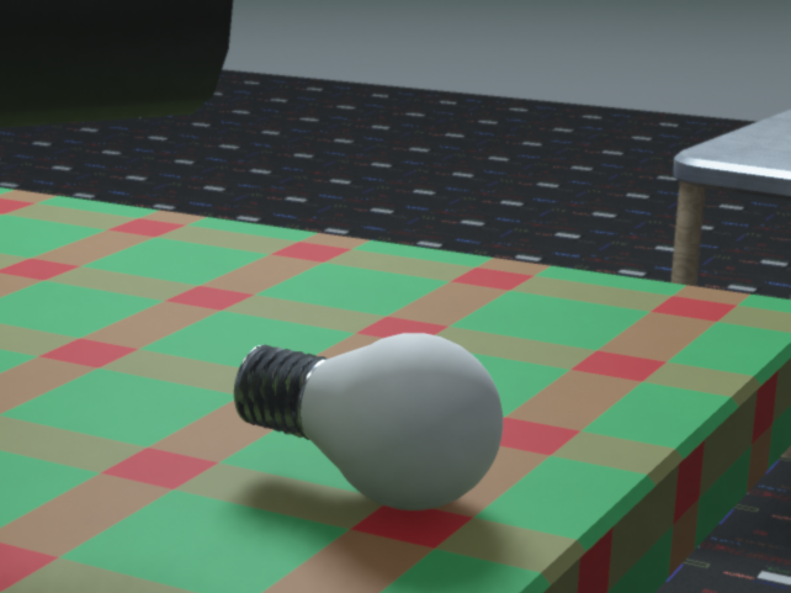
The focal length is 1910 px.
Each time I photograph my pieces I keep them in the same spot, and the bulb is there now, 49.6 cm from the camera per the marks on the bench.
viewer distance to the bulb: 49.6 cm
